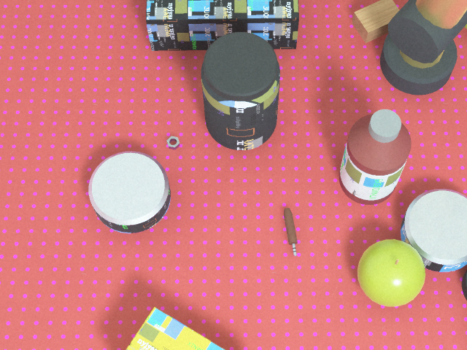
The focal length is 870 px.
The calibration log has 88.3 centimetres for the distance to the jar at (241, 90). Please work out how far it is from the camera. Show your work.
Depth ≈ 88.3 cm (your figure)
There's nothing to calculate: the depth is 88.3 cm.
